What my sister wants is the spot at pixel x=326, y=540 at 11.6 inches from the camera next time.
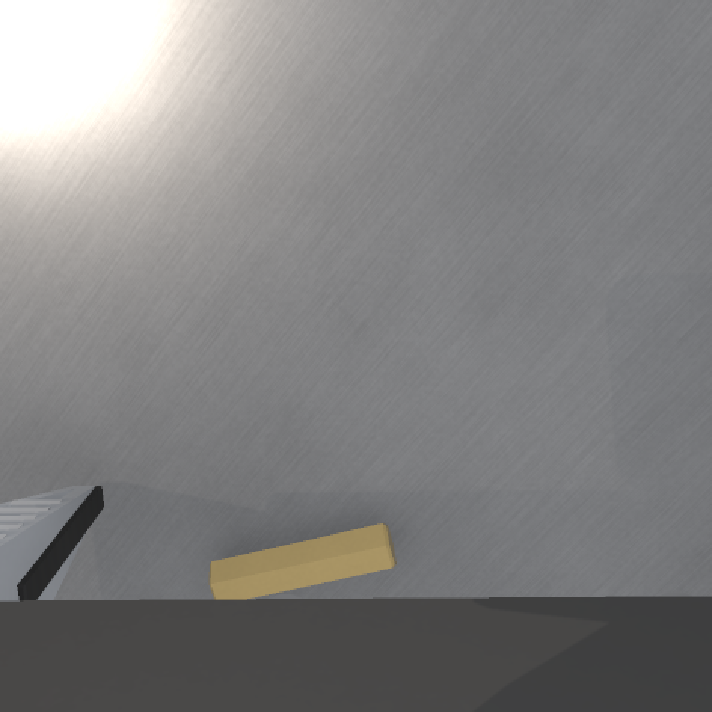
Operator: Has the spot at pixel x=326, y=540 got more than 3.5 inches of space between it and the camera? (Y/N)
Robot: Y
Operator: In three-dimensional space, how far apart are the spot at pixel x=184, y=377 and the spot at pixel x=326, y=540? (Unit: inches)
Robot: approx. 1.5 inches
